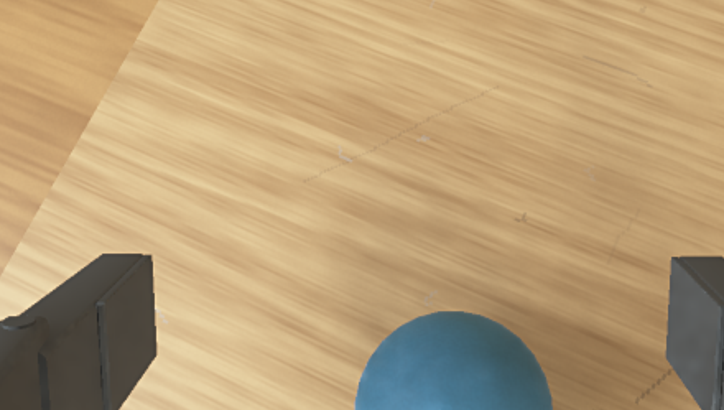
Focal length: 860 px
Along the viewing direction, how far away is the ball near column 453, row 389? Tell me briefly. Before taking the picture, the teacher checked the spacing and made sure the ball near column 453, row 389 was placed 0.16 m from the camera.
It's 0.16 m away.
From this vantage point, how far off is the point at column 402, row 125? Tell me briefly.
The depth is 0.216 m.
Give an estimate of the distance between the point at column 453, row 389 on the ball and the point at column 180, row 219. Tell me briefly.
Straight line: 0.092 m.
